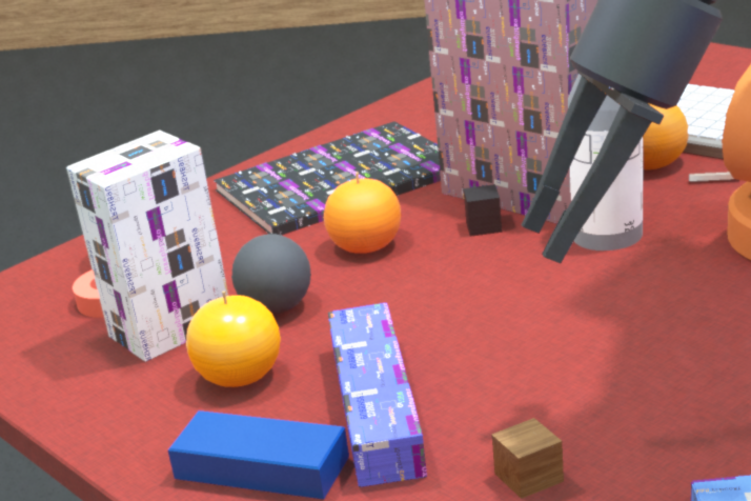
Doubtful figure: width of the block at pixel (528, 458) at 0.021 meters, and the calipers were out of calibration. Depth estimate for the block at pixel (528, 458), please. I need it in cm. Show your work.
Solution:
Physical size ≈ 4.8 cm
Edge pixels: (494, 471), (562, 444)
Size in the image = √((562 - 494)² + (471 - 444)²) = 73 px
Focal length ≈ 1290 px
Distance from the camera = focal length · physical size / size in the image = 1290 · 4.8 / 73 = 84.8 cm
